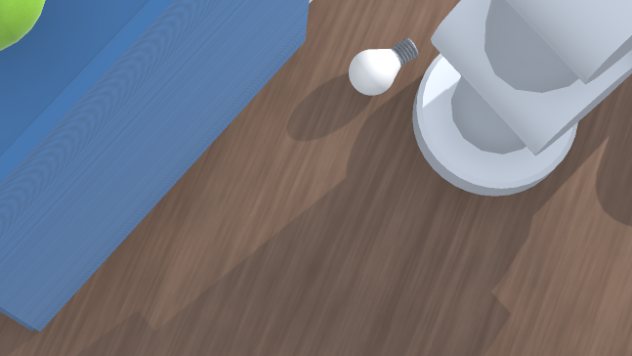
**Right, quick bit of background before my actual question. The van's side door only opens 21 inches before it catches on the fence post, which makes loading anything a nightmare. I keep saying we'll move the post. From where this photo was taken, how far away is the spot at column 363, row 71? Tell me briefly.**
Somewhere near 38 inches.

